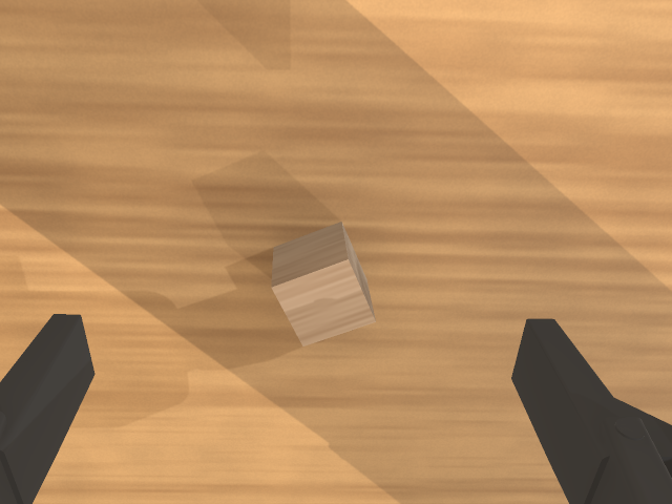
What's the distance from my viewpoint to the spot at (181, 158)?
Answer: It's roughly 17 centimeters from the lens.
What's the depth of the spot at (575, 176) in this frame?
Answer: Close to 18.2 centimeters.
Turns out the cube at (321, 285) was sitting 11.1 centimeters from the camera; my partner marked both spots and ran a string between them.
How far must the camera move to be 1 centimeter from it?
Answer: It works out to 10.1 centimeters.
